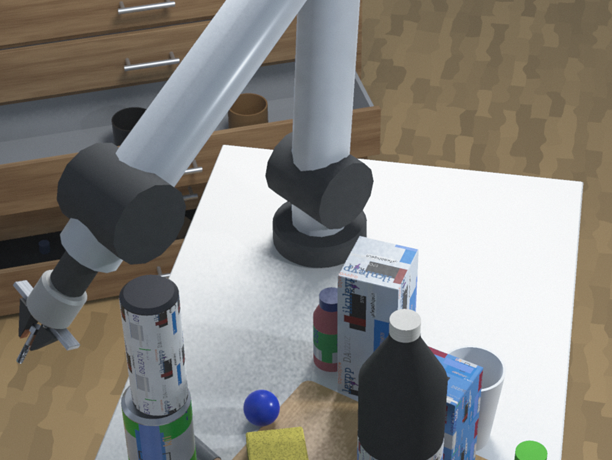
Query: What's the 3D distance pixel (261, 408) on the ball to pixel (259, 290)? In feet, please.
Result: 0.8
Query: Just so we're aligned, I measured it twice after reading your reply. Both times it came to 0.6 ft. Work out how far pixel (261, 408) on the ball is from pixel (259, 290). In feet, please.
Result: 0.6
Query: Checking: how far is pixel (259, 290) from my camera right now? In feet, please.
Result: 4.5
